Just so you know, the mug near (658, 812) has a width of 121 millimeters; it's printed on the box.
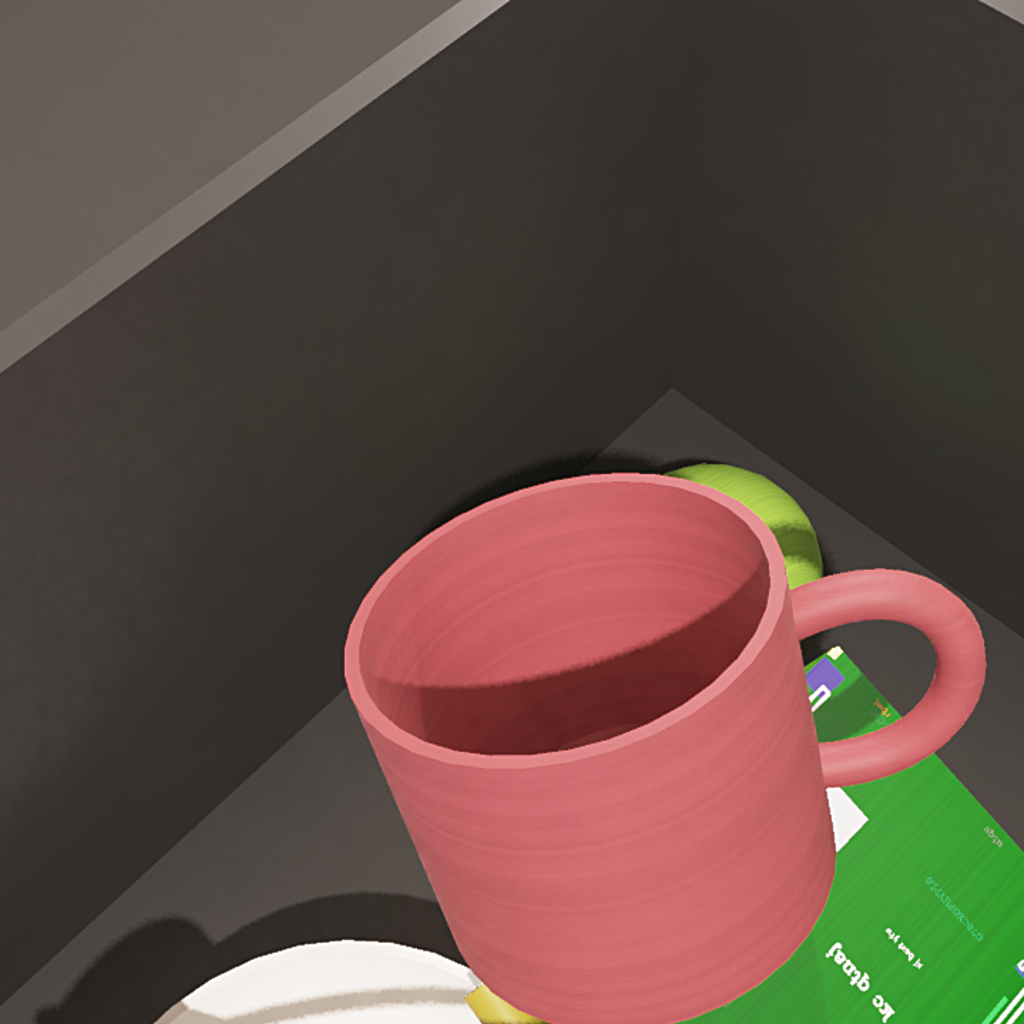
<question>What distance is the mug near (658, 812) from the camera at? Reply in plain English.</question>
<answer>Depth: 288 millimeters.</answer>
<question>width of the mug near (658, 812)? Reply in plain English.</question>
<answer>121 millimeters</answer>
